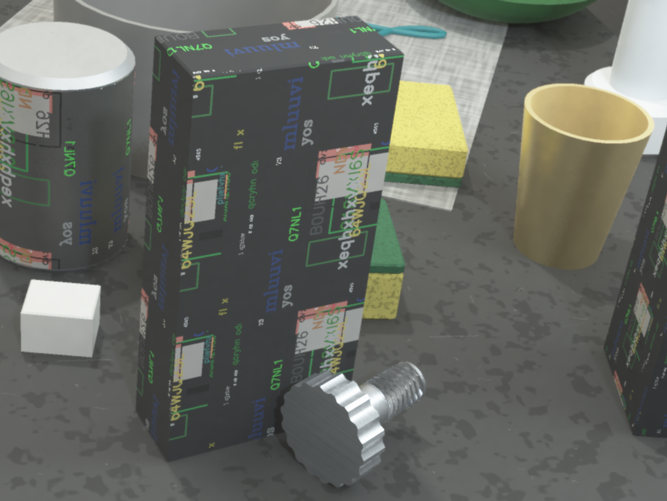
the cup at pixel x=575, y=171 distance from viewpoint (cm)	69.5
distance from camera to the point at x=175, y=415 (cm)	55.1
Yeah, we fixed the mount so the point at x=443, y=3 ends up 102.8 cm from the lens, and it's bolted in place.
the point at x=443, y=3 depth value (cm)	102.8
